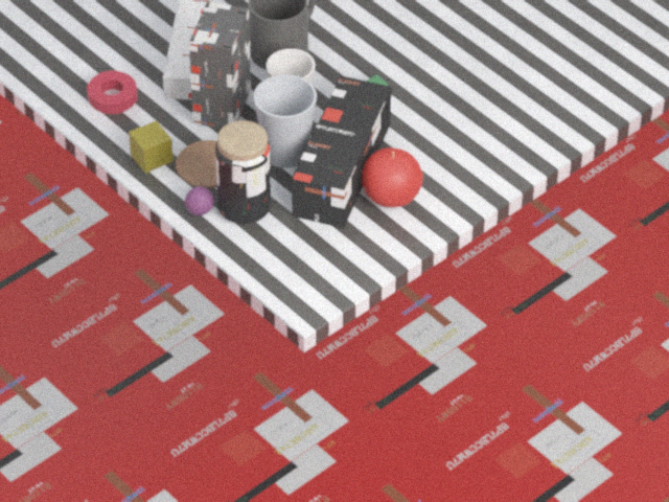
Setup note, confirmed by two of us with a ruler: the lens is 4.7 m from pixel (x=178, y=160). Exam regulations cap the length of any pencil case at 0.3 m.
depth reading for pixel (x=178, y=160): 4.7 m
